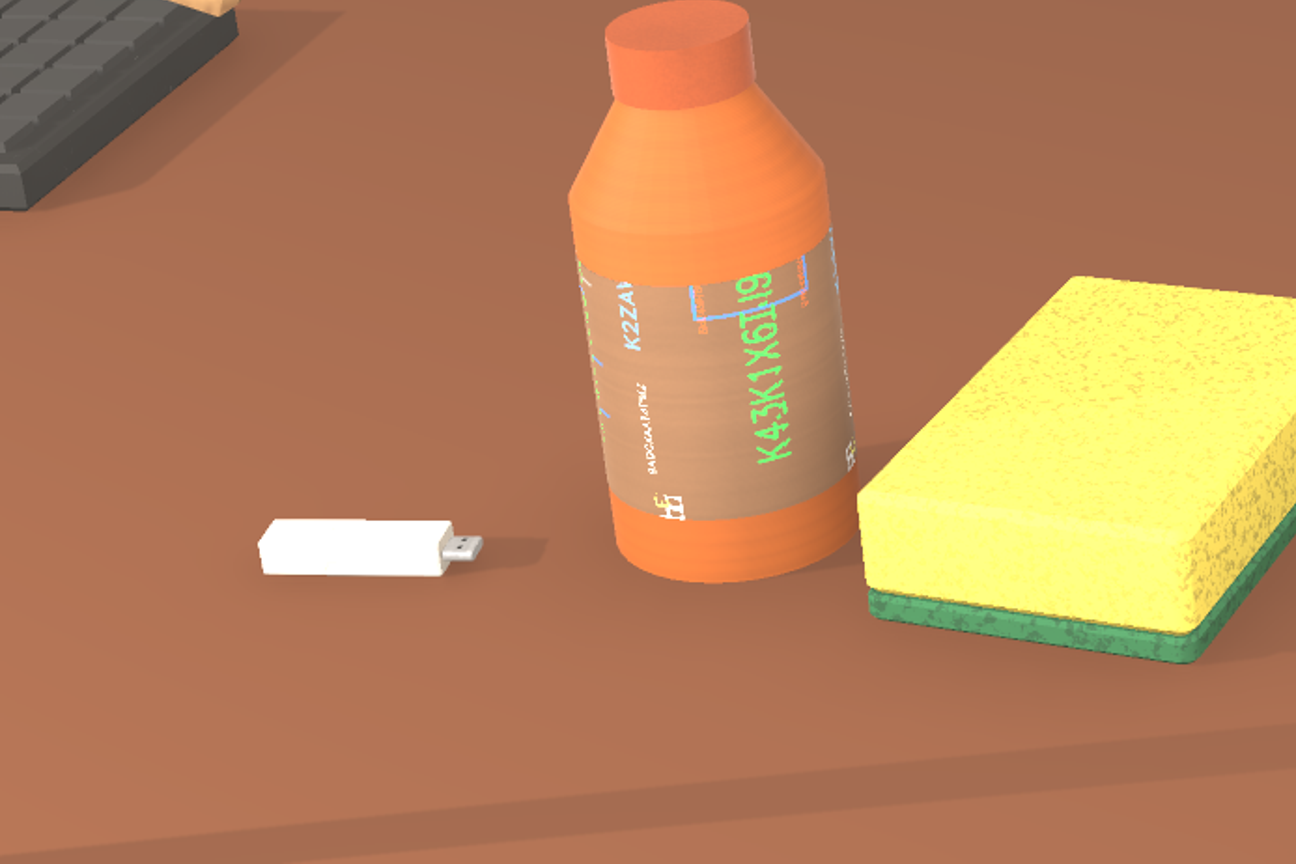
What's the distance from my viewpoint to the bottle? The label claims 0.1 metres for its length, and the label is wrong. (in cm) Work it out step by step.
Physical size ≈ 12.3 cm
Edges: (673, 0), (746, 580)
Size in the image = √((746 - 673)² + (580 - 0)²) = 585 px
Focal length ≈ 4070 px
Depth = focal length · physical size / size in the image = 4070 · 12.3 / 585 = 85.6 cm
